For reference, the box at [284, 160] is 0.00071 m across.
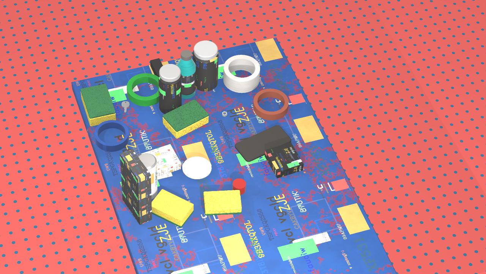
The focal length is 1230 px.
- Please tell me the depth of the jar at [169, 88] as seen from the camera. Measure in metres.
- 3.31 m or so.
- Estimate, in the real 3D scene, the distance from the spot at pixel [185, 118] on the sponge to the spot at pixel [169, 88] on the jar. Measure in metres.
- It comes to 0.1 m.
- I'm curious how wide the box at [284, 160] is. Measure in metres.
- It looks closer to 0.08 m, so I'd double-check that 0.00071 m.
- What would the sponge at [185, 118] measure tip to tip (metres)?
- I make the sponge at [185, 118] about 0.11 m.
